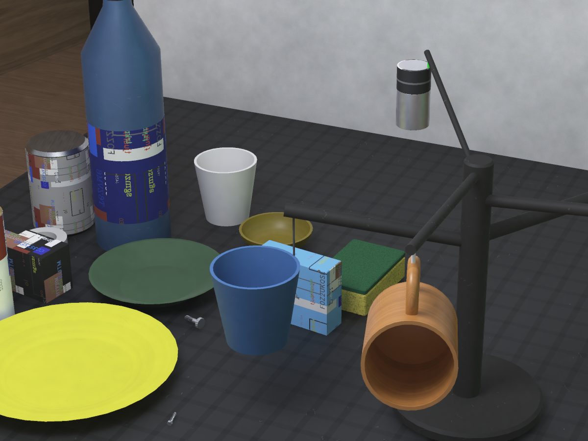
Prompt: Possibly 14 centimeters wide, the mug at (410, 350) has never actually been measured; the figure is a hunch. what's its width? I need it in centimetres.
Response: 7.2

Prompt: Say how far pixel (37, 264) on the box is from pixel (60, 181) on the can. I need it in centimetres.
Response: 15.3

